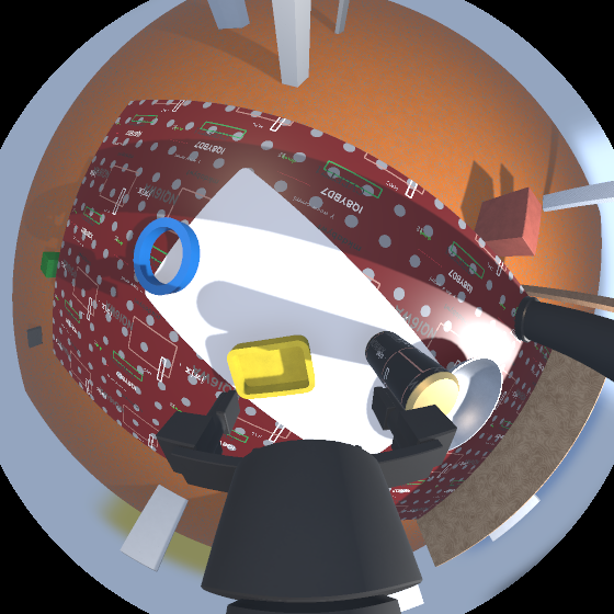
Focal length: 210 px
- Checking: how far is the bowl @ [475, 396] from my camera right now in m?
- Approximately 0.275 m.
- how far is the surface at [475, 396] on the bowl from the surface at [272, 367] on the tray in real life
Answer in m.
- Close to 0.352 m.
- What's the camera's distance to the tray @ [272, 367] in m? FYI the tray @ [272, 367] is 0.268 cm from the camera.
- 0.268 cm can't be right. It looks like about 0.268 m.
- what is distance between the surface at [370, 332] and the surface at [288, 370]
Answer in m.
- Looks like 0.115 m.
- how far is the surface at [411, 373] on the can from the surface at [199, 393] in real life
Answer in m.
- Somewhere around 0.287 m.
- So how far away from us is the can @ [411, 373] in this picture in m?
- That's 0.154 m.
